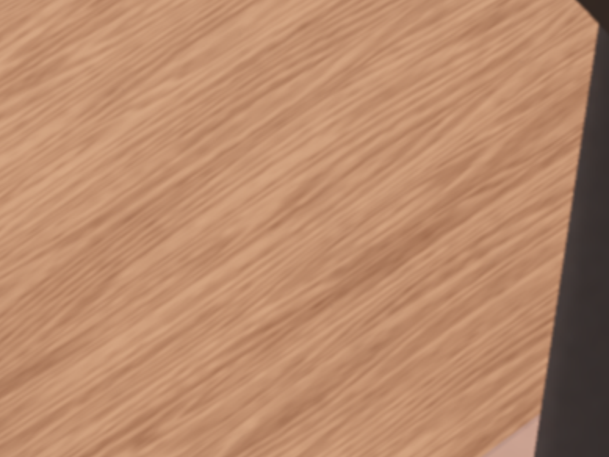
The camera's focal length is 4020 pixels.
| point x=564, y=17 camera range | 2049mm |
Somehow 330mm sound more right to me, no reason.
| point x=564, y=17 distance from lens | 2049mm |
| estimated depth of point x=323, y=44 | 2039mm |
